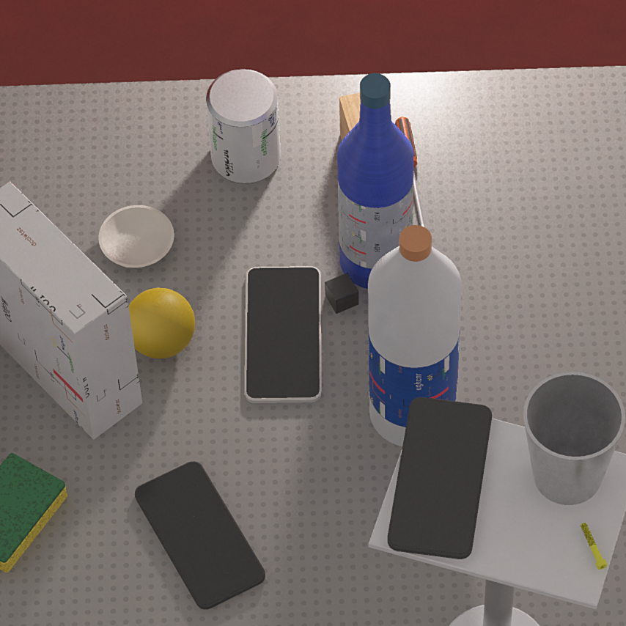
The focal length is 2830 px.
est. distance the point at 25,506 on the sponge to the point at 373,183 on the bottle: 1.5 ft
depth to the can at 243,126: 9.6 ft
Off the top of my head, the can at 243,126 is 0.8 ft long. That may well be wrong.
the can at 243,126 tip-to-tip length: 0.4 ft
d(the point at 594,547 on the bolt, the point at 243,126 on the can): 2.3 ft
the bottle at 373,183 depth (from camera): 9.1 ft
